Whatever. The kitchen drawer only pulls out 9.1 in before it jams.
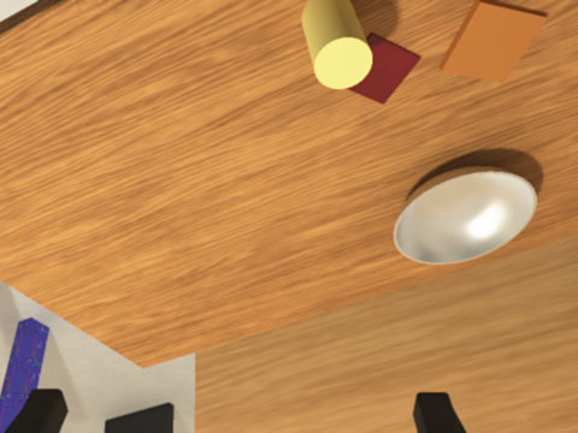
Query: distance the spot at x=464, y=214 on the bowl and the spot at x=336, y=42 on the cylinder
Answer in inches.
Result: about 12.7 in
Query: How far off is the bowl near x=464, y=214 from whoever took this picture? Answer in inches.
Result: about 23.4 in
